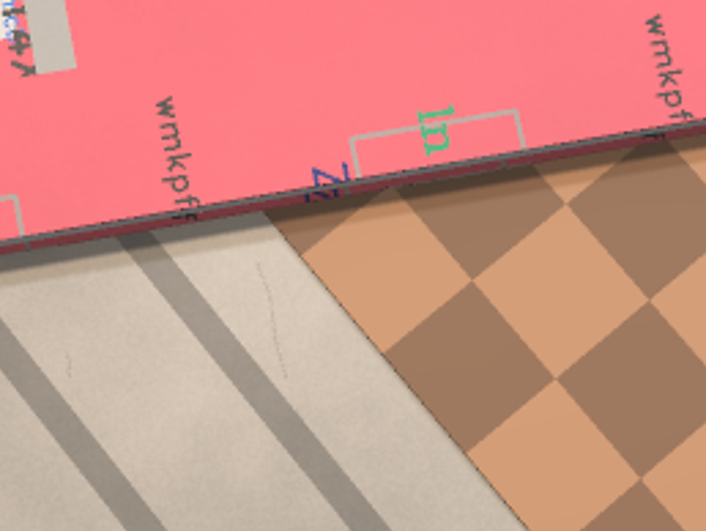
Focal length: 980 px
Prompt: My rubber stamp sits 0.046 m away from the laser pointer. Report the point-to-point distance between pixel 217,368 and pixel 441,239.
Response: It's about 0.046 m.

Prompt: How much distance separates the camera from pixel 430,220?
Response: Roughly 0.183 m.

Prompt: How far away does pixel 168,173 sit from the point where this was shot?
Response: Somewhere near 0.164 m.

